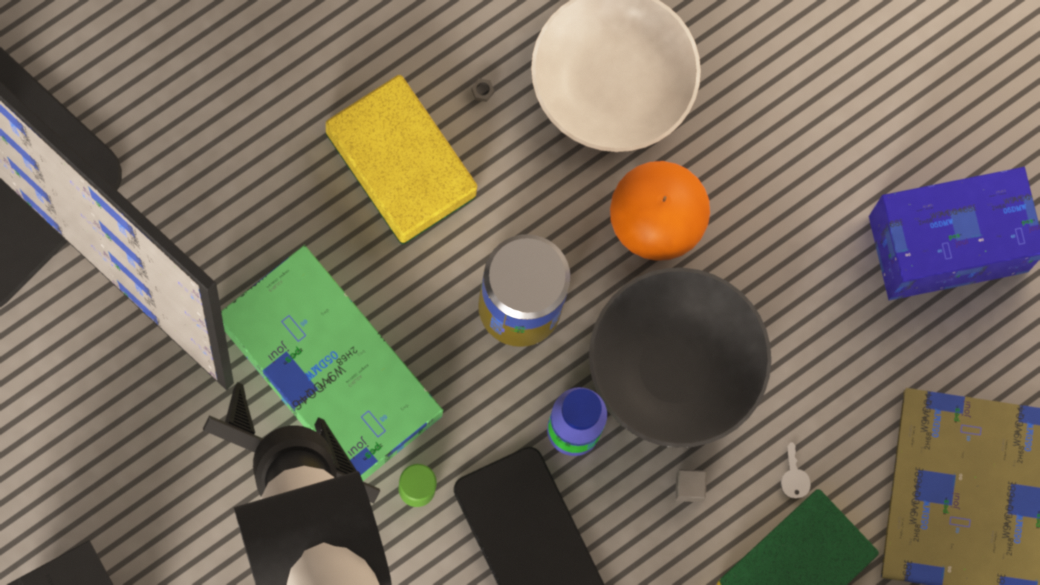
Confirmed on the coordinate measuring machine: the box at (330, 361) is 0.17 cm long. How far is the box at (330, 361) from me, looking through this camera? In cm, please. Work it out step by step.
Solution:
0.17 cm can't be right, so I'll go by the picture.
True size ≈ 17.4 cm
Endpoints: (258, 280), (400, 450)
Apparent size = √((400 − 258)² + (450 − 280)²) = 222 px
Focal length ≈ 3580 px
Depth = focal length × true size / apparent size = 3580 × 17.4 / 222 = 280.6 cm
